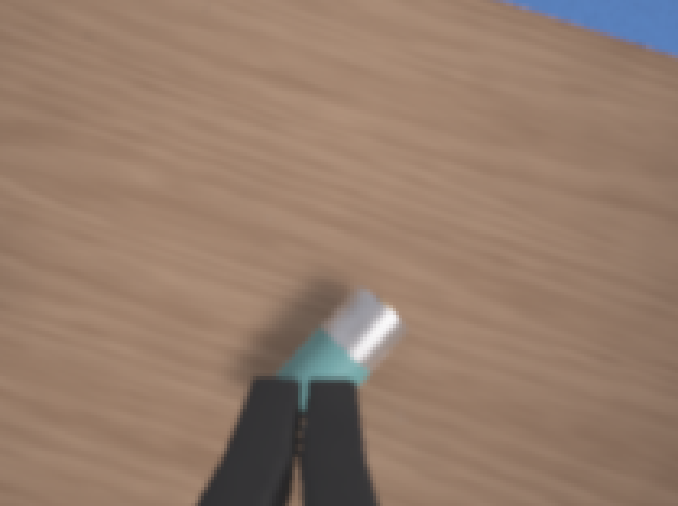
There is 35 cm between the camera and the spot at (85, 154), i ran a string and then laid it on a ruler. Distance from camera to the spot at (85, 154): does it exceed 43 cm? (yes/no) No
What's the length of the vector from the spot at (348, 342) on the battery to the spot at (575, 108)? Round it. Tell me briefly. 19 cm
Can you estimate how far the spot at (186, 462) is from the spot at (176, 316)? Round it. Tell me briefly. 8 cm
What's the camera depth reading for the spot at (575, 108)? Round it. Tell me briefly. It's 35 cm away.
